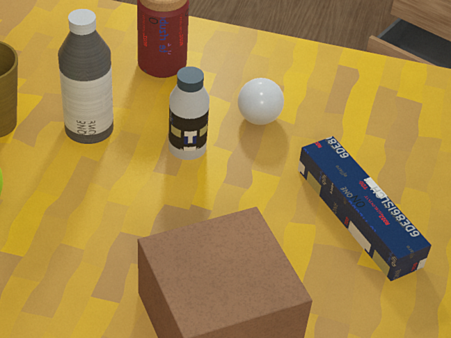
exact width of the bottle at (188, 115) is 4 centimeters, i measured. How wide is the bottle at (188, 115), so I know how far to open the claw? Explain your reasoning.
True span = 4.0 cm (as stated)
No estimate is needed, so the answer is 4.0 cm.
